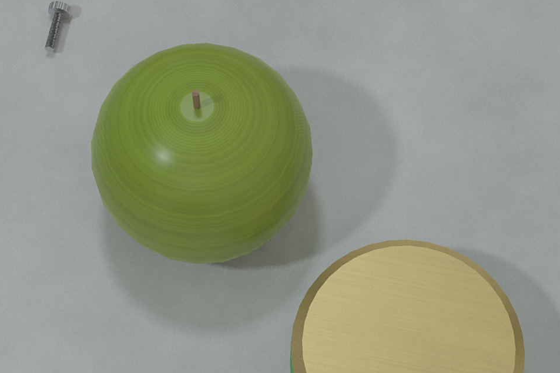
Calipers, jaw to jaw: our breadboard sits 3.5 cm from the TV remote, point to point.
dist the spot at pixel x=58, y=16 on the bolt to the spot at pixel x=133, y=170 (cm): 12.3
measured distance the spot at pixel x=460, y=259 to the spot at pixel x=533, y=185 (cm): 6.8
